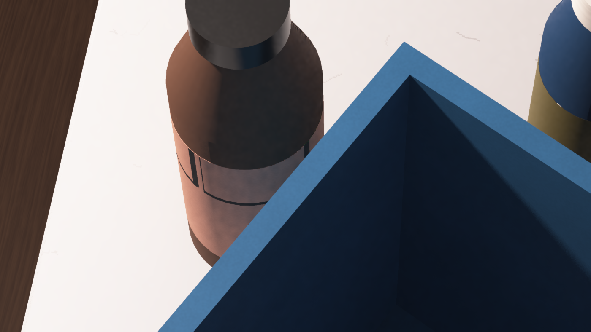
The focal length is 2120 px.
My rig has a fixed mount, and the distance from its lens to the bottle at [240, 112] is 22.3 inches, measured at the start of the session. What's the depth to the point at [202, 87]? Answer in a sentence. The camera is 22.2 inches from the point at [202, 87].
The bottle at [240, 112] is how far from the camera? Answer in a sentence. I'll go with the given 22.3 inches.
